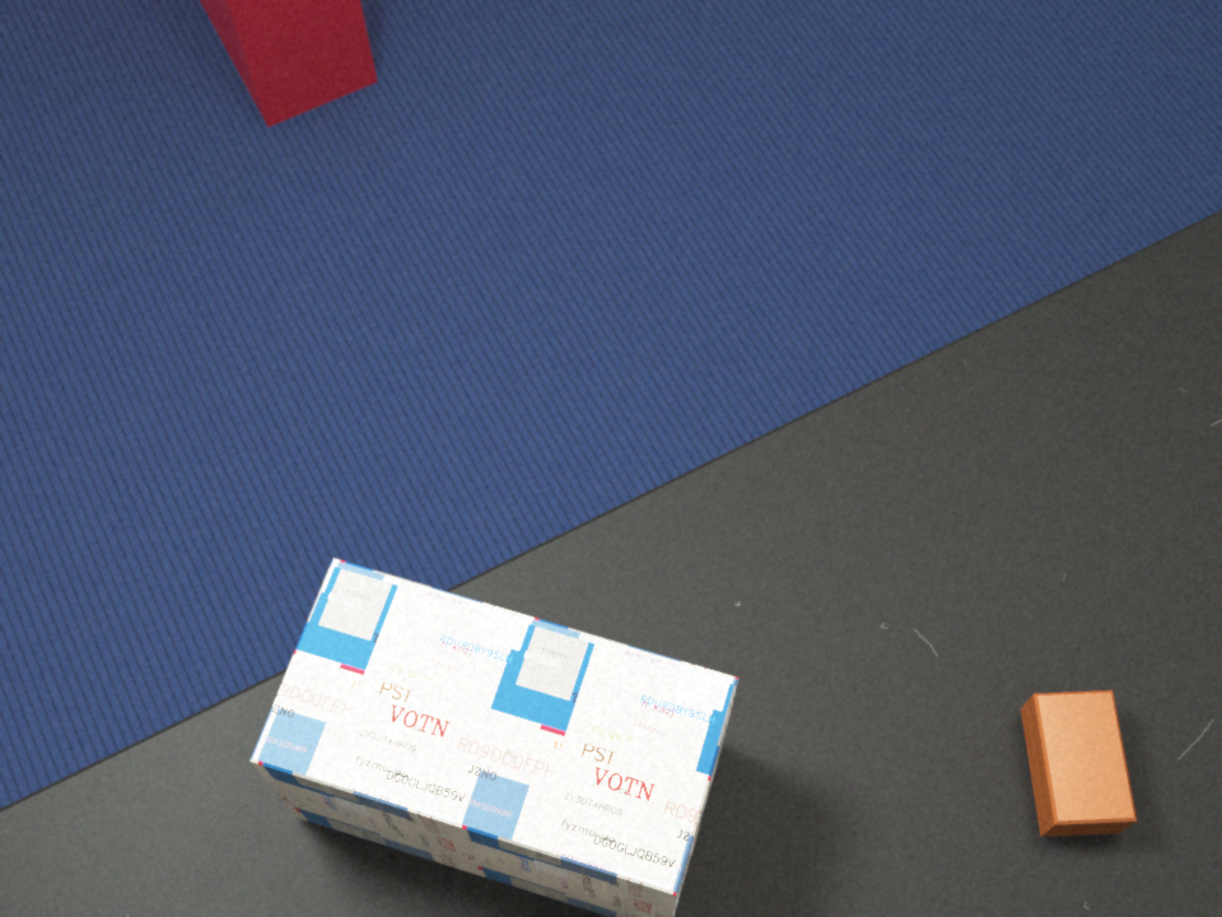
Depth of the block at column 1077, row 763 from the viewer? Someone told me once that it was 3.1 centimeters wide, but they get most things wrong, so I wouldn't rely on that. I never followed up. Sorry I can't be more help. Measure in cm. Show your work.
Real span ≈ 2.9 cm
Edge pixels: (1031, 770), (1124, 755)
Apparent span = √((1124 − 1031)² + (770 − 755)²) = 94 px
Focal length ≈ 1570 px
Depth = focal length × real span ÷ apparent span = 1570 × 2.9 ÷ 94 = 48.4 cm
